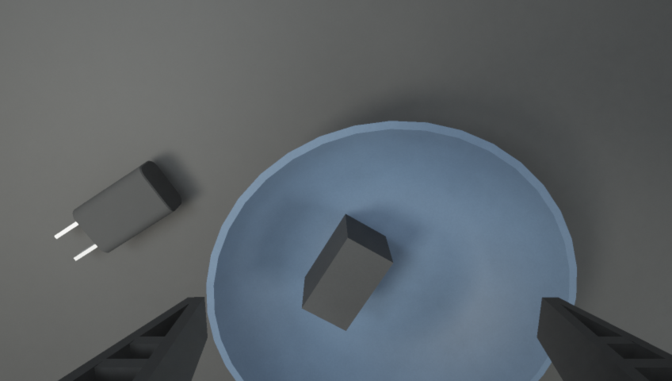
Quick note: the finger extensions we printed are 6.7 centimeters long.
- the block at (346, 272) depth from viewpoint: 20 centimeters
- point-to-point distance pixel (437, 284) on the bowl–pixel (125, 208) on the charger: 15 centimeters
